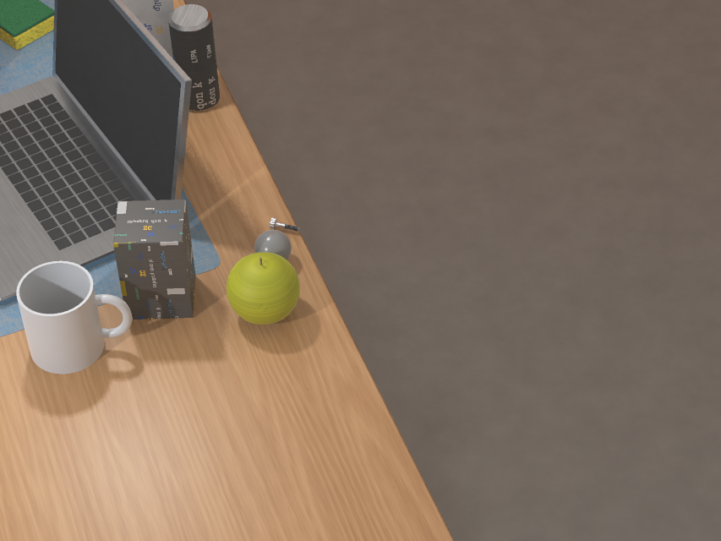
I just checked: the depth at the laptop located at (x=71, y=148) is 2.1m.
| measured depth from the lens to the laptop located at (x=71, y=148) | 2.1m. |
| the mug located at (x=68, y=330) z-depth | 1.81m. |
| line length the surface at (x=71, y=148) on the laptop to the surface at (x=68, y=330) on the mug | 0.37m. |
